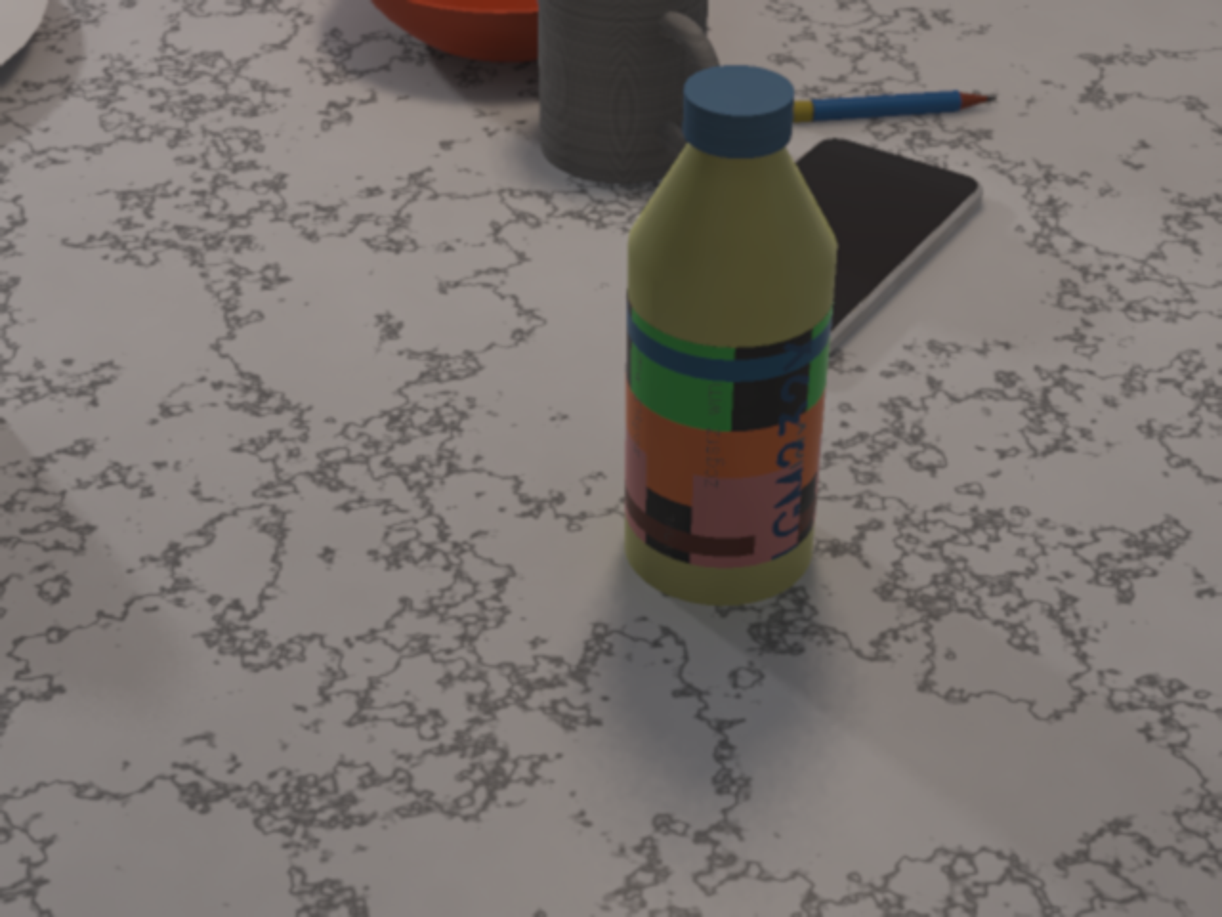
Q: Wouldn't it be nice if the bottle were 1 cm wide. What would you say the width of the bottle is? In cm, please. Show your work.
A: Distance from the camera: about 61.3 cm
Edge pixels: (626, 330), (829, 339)
Apparent size = sqrt((829 - 626)^2 + (339 - 330)^2) = 203 px
Focal length: about 2140 px
Physical size = distance from the camera * apparent size / focal length = 61.3 * 203 / 2140 = 5.8 cm
